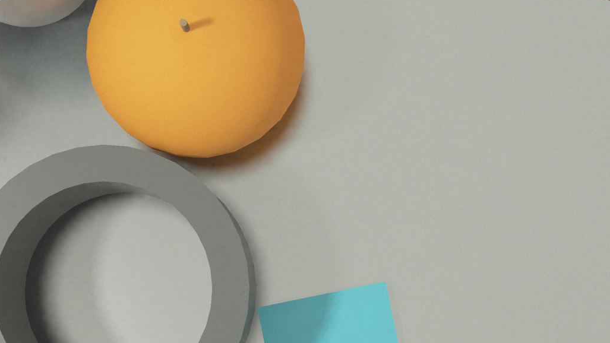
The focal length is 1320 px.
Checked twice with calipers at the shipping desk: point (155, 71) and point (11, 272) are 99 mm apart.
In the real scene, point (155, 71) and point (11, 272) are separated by 99 mm, point to point.
